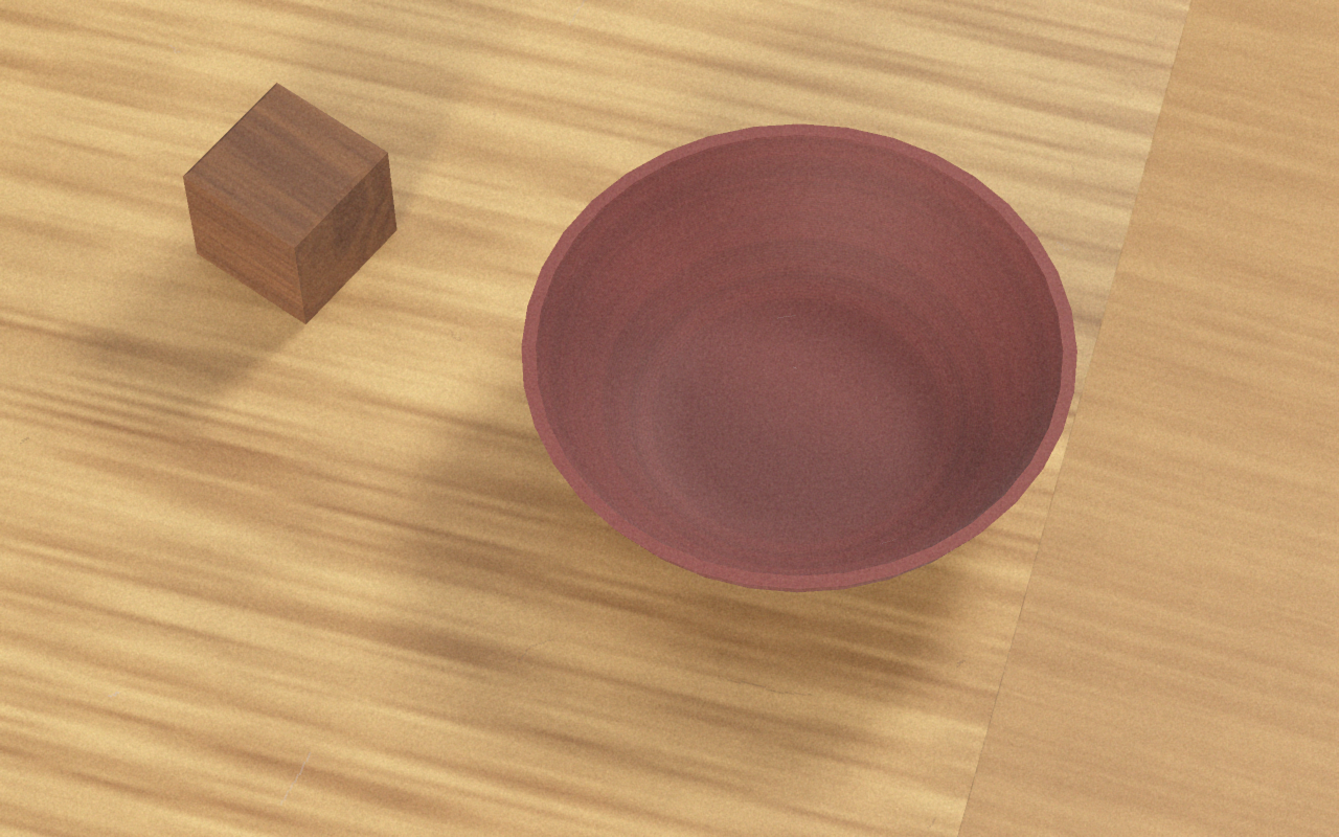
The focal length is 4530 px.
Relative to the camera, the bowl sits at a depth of 0.987 meters.
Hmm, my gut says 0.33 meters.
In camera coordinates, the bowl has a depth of 0.987 meters.
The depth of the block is 0.977 meters.
